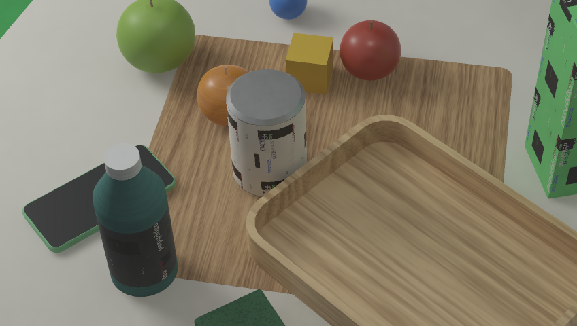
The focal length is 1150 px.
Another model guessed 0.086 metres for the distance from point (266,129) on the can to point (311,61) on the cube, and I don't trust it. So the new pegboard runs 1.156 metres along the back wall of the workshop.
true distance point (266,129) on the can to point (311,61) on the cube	0.166 metres.
